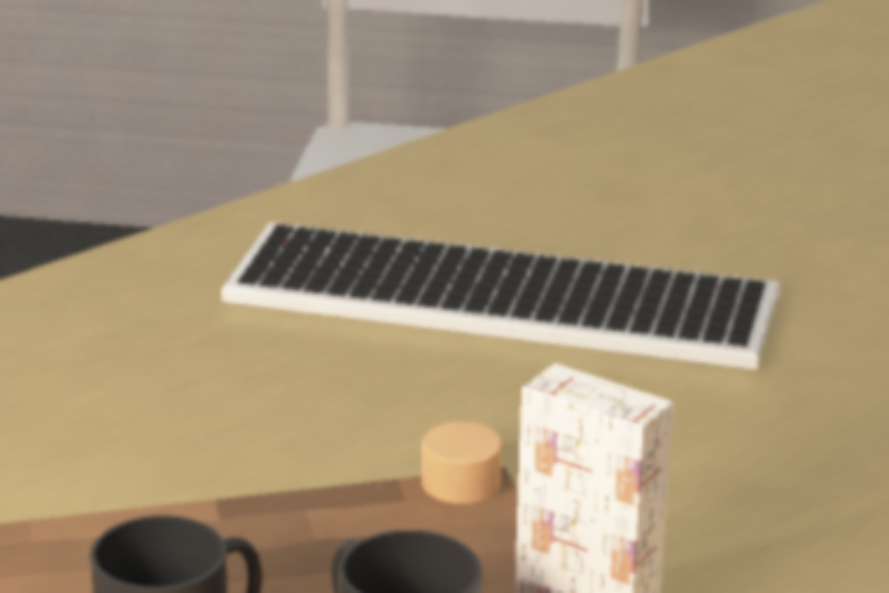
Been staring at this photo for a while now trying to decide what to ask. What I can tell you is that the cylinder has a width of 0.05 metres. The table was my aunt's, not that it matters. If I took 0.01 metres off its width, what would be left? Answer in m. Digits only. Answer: 0.04
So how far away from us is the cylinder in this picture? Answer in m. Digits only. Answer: 1.63
